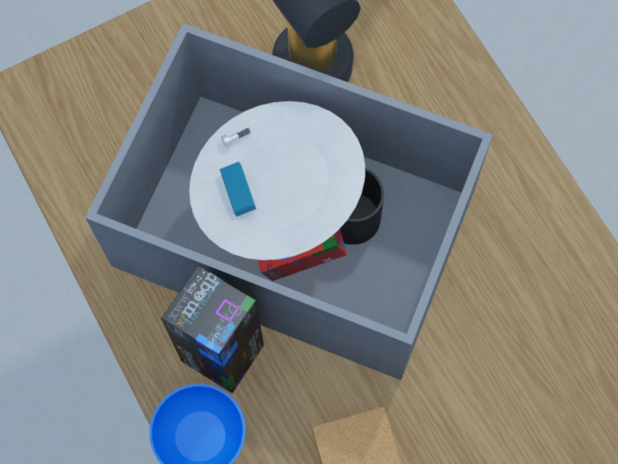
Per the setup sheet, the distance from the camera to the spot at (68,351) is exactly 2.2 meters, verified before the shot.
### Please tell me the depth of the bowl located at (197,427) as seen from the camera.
1.32 meters.

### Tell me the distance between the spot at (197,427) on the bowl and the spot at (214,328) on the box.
0.19 meters.

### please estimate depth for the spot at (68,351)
2.2 meters.

